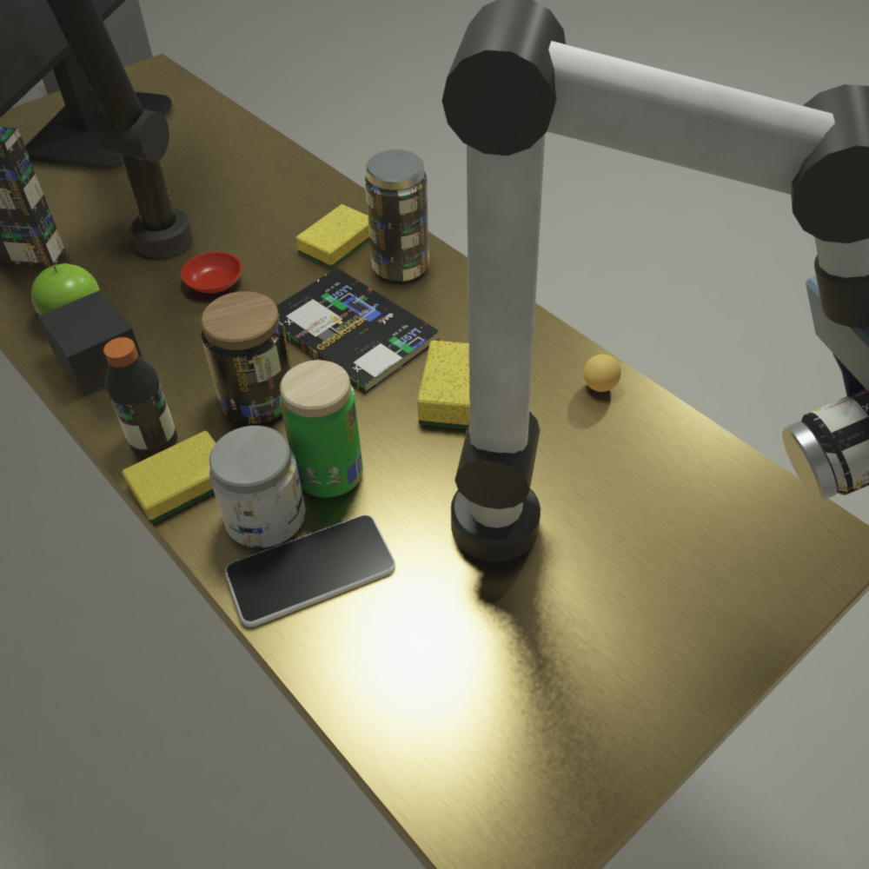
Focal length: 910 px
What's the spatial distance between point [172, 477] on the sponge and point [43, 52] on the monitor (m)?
0.745
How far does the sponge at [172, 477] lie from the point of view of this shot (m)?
0.945
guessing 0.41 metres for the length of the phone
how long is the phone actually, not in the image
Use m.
0.156
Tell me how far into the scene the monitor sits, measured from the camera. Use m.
1.299
